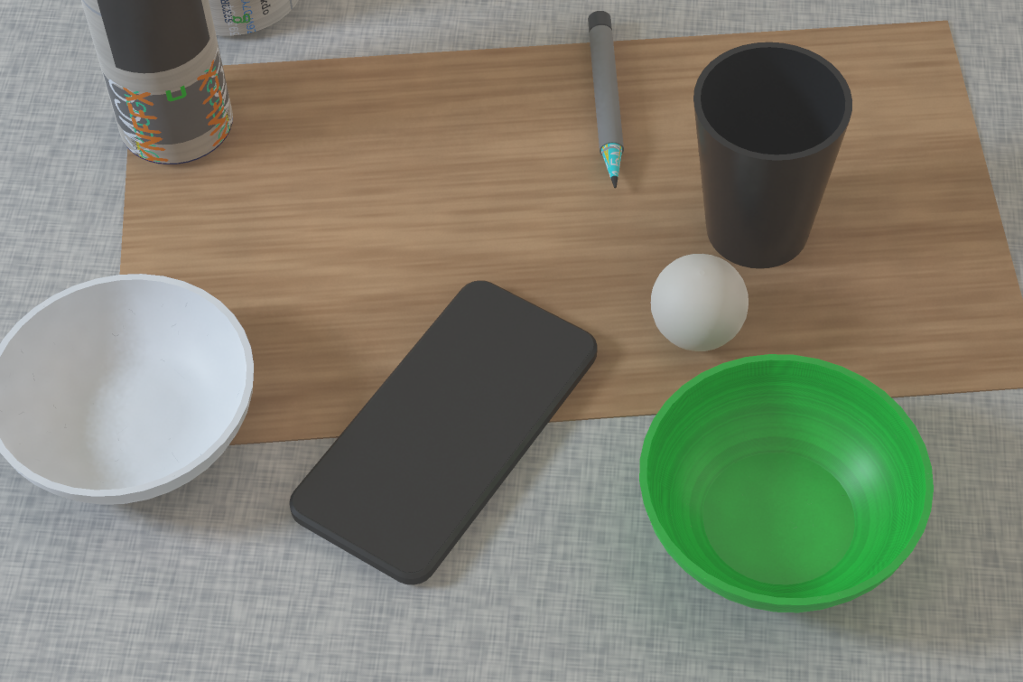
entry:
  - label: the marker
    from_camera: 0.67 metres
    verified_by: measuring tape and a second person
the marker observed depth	0.67 metres
